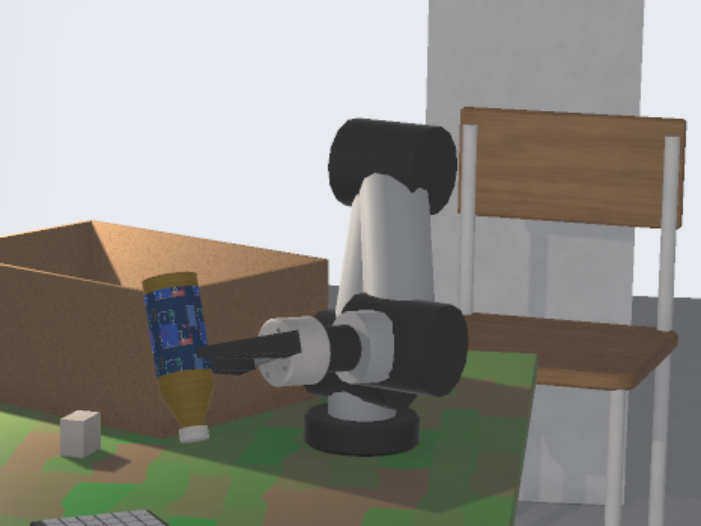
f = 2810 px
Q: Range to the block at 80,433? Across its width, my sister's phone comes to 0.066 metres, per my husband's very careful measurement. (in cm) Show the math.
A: Real span ≈ 4.7 cm
Endpoints: (60, 434), (100, 434)
Apparent span = 100 - 60 = 40 px
Depth = focal length * real span / apparent span = 2810 * 4.7 / 40 = 330.2 cm
